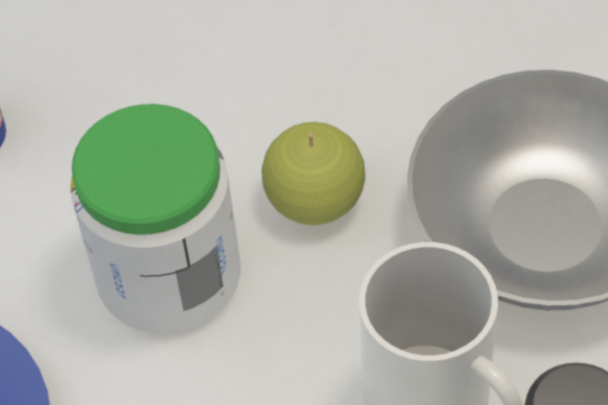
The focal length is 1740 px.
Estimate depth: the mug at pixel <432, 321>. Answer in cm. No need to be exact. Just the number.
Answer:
99
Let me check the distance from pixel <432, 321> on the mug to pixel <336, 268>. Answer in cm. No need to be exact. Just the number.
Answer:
9
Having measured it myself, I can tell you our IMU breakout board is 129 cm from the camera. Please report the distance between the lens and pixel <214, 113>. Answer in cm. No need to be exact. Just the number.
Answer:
112
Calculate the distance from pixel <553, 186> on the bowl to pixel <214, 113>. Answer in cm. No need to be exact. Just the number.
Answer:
22
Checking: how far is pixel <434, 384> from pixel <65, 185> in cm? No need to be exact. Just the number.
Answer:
31
